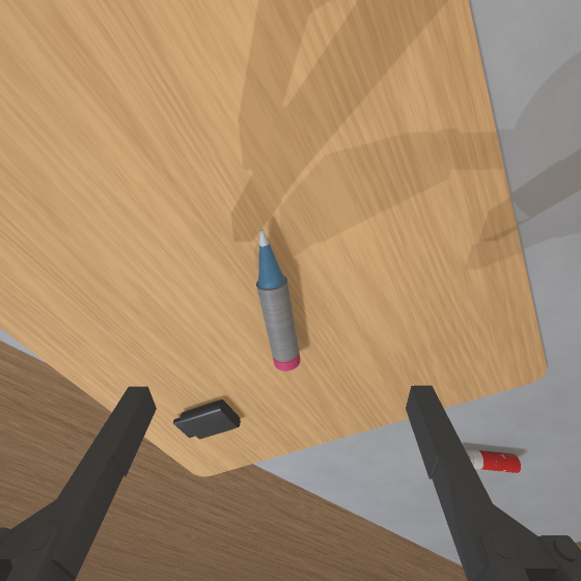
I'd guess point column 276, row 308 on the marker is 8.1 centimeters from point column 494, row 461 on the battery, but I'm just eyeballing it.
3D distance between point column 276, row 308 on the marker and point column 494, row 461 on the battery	23 centimeters
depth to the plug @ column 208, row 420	24 centimeters
